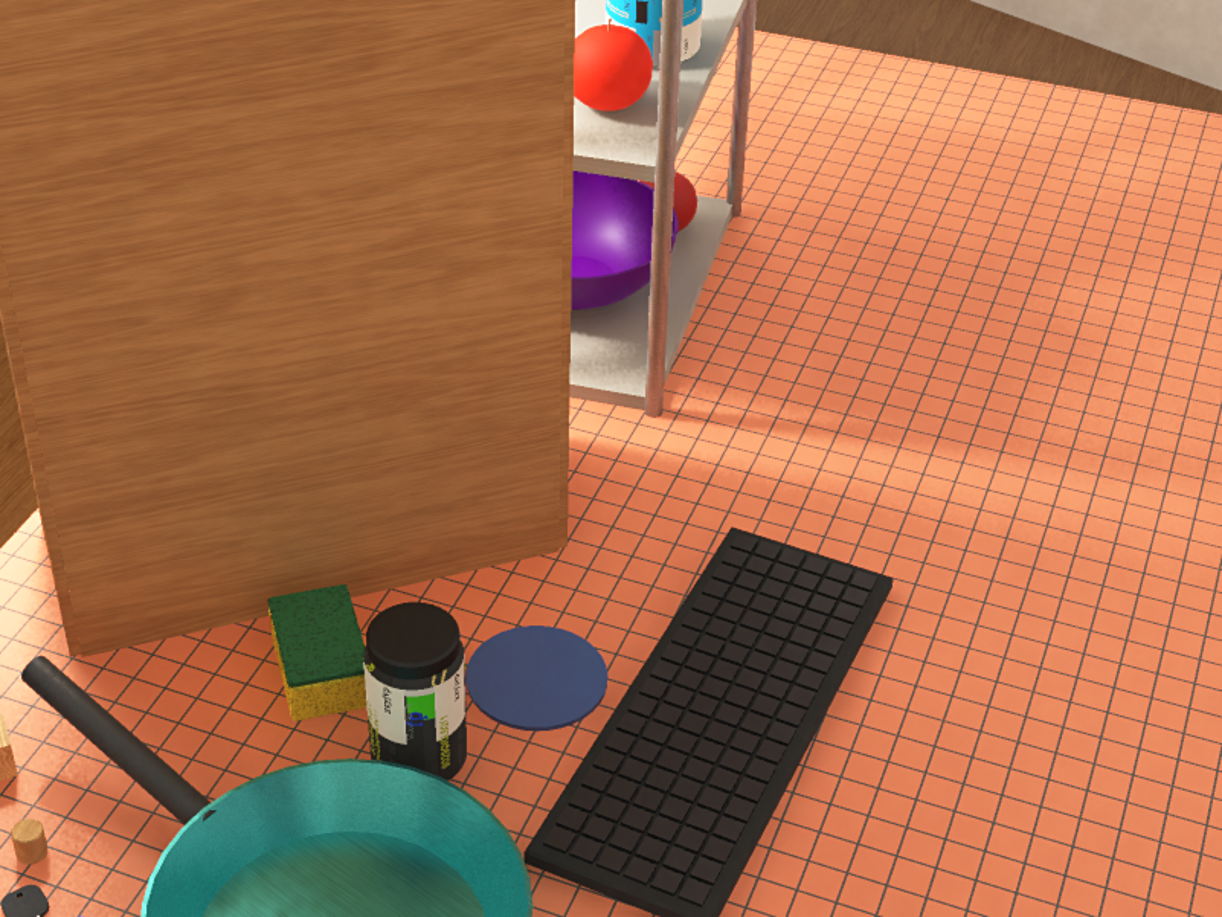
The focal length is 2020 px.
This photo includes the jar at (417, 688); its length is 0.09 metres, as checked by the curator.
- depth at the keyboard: 1.12 metres
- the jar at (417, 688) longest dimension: 0.09 metres
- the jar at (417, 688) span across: 0.05 metres
